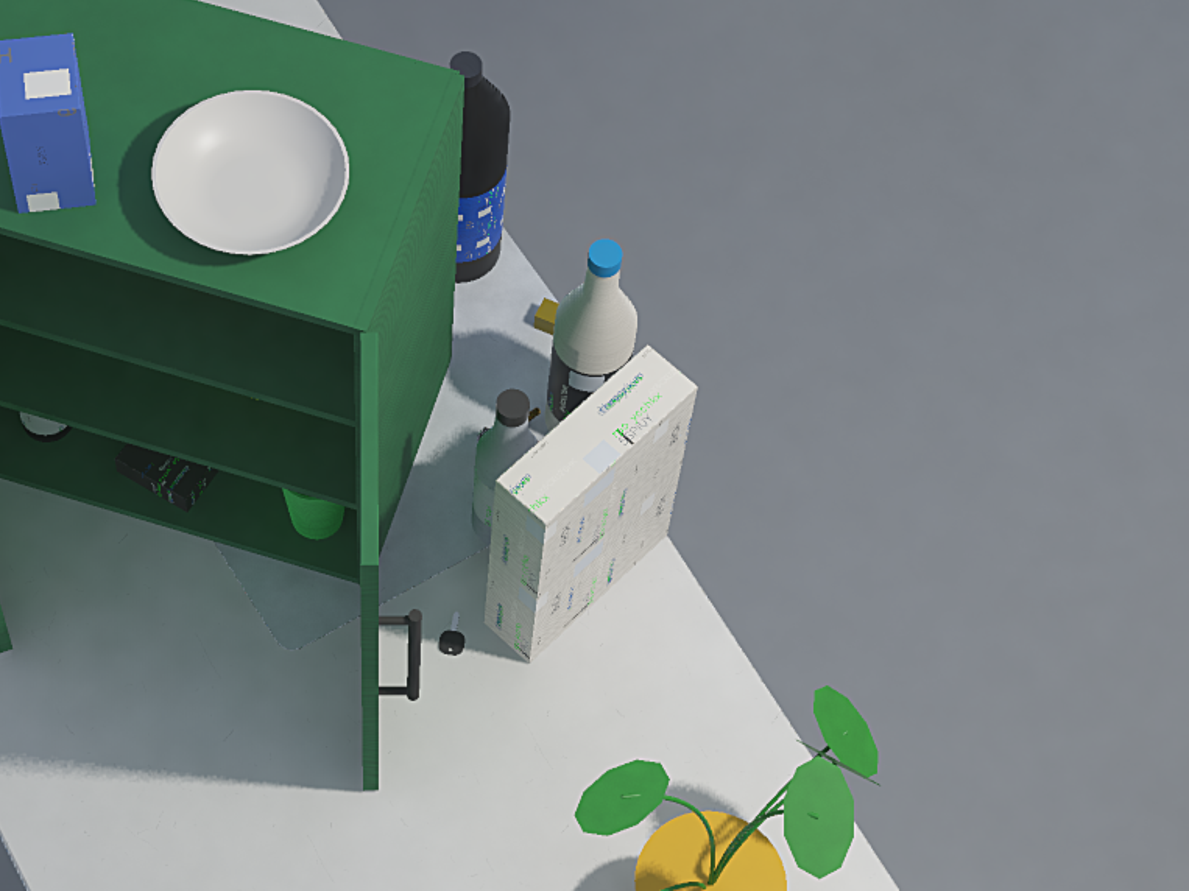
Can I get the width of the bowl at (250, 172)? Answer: approximately 0.16 m
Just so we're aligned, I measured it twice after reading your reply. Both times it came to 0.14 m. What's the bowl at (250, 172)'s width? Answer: 0.14 m
